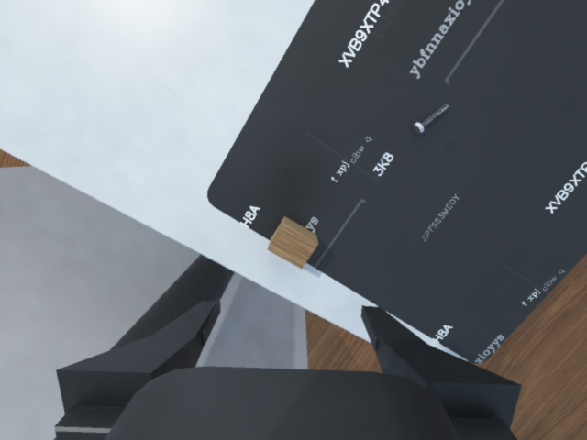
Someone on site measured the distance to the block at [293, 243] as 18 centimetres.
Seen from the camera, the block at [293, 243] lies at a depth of 18 centimetres.
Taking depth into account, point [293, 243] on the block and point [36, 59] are 19.6 centimetres apart.
